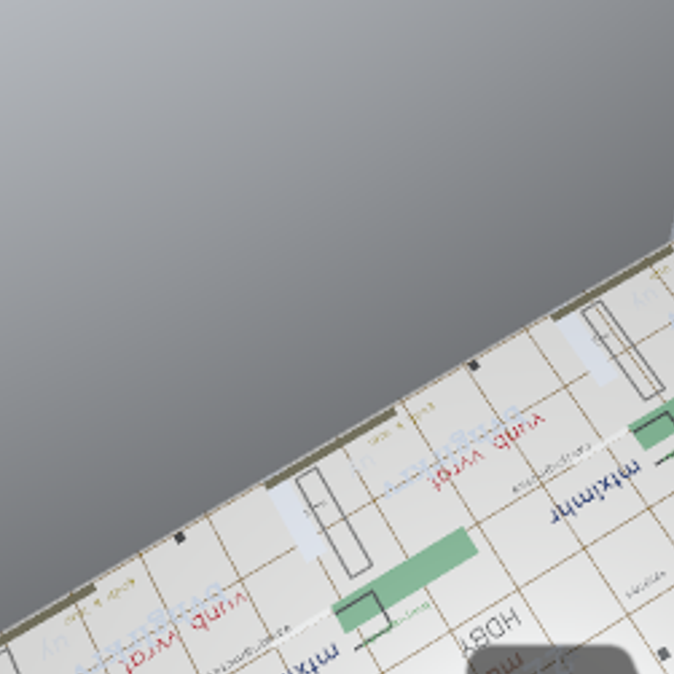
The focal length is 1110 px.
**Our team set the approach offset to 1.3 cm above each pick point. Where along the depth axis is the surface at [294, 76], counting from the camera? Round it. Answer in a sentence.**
The range from the camera to the surface at [294, 76] is 67 cm.

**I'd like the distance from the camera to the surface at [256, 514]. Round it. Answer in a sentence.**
The distance between the lens and the surface at [256, 514] is 53 cm.

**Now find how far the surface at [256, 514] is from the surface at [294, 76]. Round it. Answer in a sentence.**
The distance from the surface at [294, 76] to the surface at [256, 514] is 28 cm.

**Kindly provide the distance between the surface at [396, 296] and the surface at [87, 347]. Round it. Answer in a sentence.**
The vector from the surface at [396, 296] to the surface at [87, 347] has a length of 28 cm.

